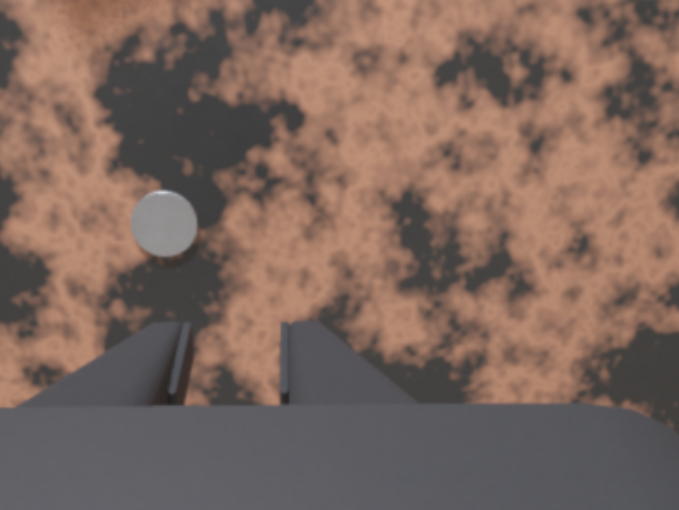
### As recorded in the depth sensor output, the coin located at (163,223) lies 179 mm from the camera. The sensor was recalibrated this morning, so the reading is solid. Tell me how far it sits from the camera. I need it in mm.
179 mm.

